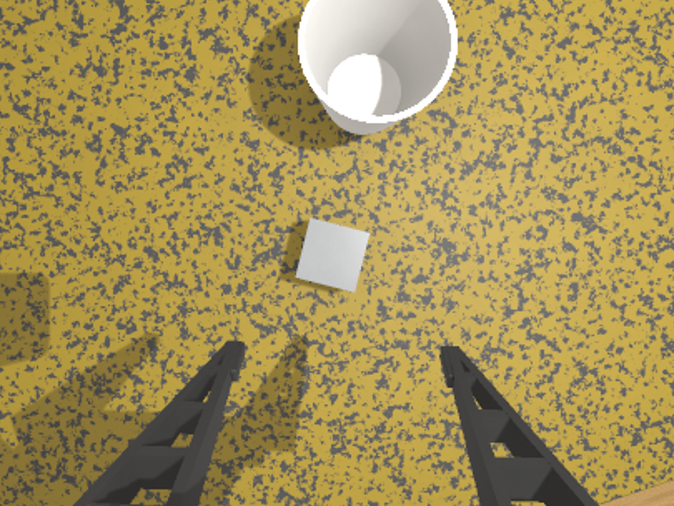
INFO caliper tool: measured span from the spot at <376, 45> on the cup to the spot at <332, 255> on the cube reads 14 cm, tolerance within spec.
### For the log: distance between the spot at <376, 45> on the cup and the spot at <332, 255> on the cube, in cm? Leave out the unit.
14

